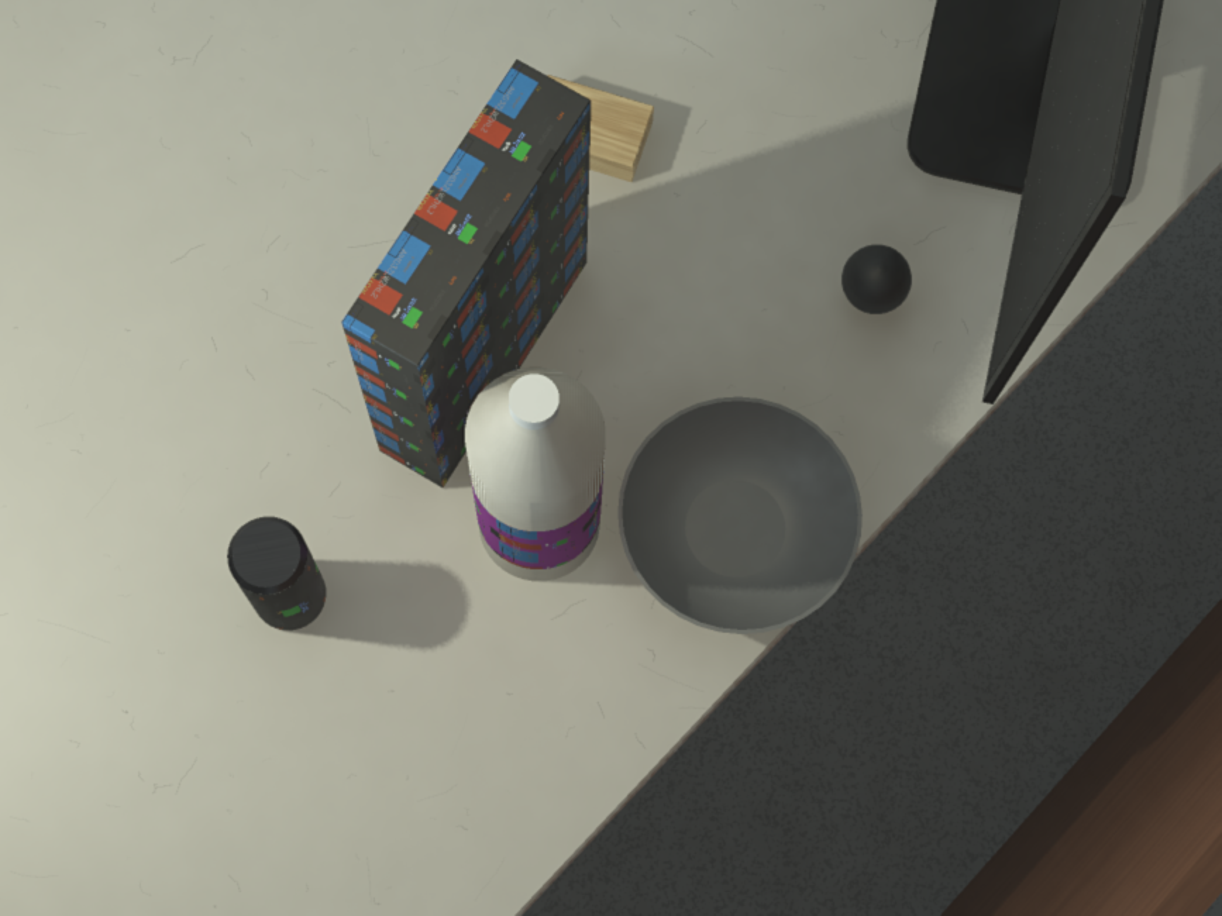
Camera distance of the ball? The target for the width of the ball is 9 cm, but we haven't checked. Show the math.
Real span ≈ 5.0 cm
Opposite edges: (842, 279), (911, 279)
Span in pixels = 911 - 842 = 69 px
Focal length ≈ 2260 px
Distance from the camera = focal length · real span / span in pixels = 2260 · 5.0 / 69 = 163.8 cm
